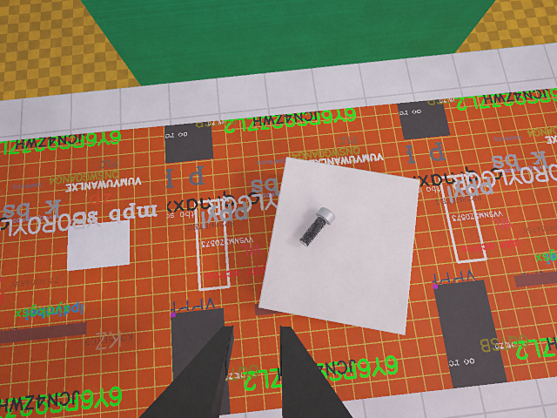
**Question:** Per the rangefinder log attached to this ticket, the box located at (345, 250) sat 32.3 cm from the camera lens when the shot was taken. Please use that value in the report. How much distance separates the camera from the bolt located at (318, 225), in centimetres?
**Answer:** 31.5 cm

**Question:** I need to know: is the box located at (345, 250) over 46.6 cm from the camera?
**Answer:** no

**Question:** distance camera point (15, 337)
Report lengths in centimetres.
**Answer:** 36.2 cm

